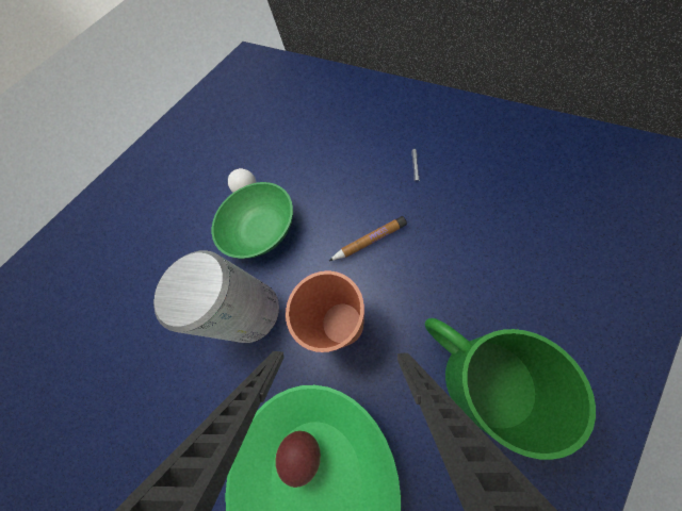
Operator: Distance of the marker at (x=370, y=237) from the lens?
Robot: about 31.4 cm
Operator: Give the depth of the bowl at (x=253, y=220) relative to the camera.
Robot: about 37.4 cm
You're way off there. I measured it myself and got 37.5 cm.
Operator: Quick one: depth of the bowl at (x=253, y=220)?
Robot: 37.5 cm
